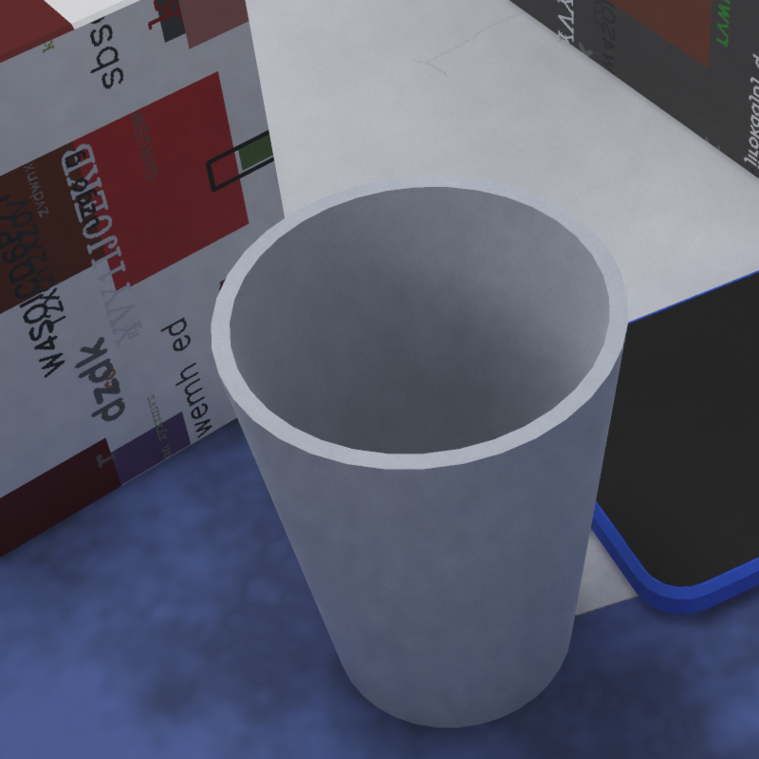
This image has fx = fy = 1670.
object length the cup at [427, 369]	10 cm
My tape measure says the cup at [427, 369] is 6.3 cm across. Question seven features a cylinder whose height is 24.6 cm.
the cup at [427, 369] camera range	31.8 cm
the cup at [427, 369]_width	6.3 cm
